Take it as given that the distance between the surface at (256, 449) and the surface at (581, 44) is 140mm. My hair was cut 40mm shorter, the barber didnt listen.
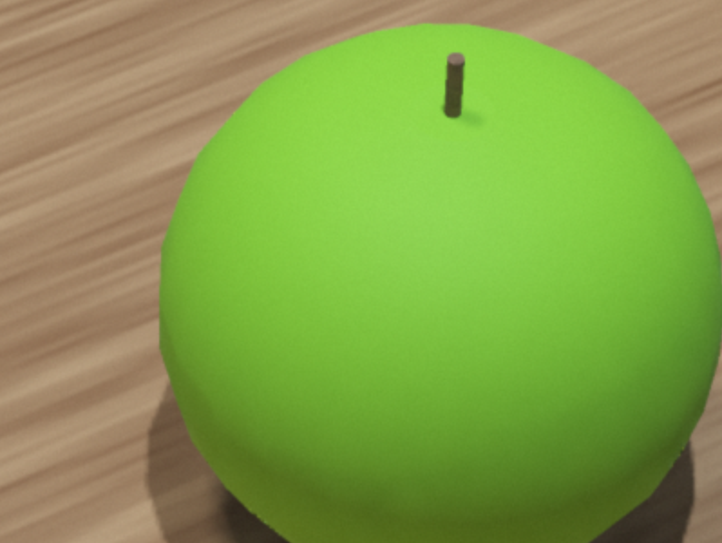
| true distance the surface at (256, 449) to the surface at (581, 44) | 140mm |
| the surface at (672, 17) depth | 733mm |
